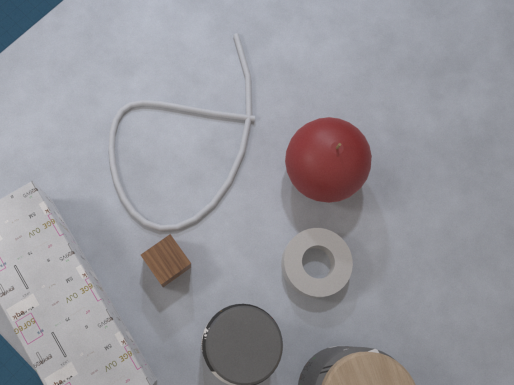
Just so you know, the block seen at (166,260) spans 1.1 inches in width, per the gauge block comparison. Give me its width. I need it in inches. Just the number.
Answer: 1.1
